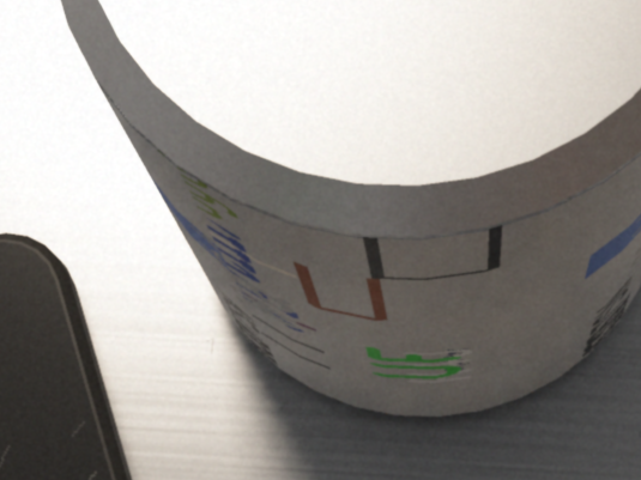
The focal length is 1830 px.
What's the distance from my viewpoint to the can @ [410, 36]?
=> Approx. 7 inches.
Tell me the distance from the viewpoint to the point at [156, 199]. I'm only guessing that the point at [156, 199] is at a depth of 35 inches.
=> Approx. 12 inches.
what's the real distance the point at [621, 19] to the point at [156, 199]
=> Approx. 5 inches.
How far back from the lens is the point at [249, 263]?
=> Approx. 8 inches.
